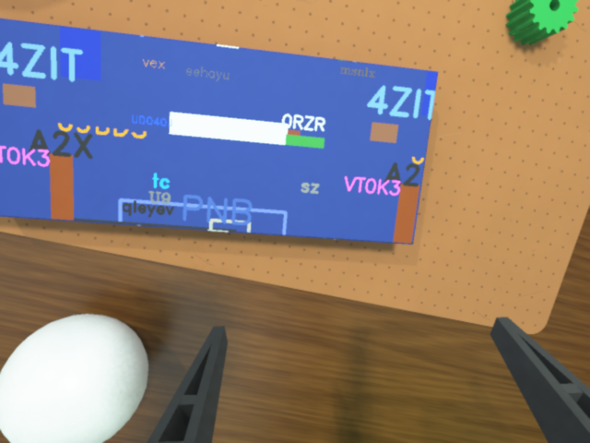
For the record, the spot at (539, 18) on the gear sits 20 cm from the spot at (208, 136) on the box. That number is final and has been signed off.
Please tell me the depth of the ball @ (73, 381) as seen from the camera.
around 16.4 cm
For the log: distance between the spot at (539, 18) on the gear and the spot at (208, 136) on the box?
20 cm
